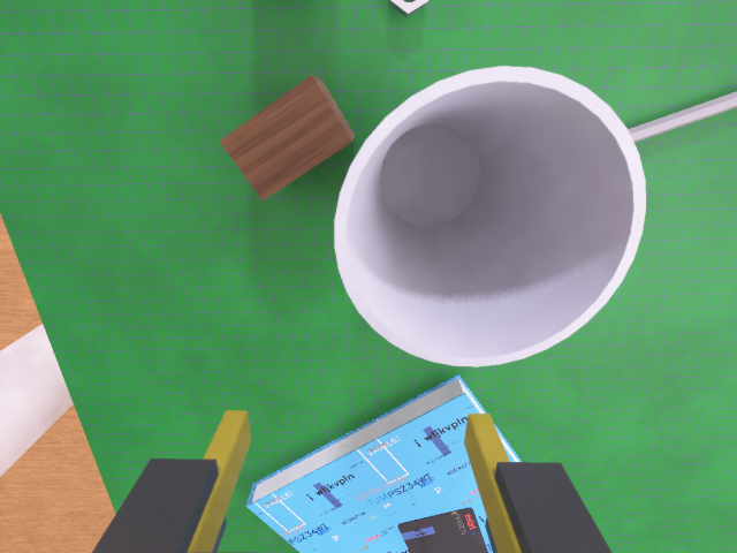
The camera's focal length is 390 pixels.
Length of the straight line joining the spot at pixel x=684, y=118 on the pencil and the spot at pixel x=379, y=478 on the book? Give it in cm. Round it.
Roughly 26 cm.
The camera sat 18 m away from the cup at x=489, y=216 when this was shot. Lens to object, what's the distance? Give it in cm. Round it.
That 18 m doesn't fit this picture. I'd estimate 18 cm.
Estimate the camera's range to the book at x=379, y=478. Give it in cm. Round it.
Roughly 26 cm.
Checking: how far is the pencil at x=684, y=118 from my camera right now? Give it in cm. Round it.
That's 18 cm.
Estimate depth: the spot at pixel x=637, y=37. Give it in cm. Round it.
I'd say 18 cm.
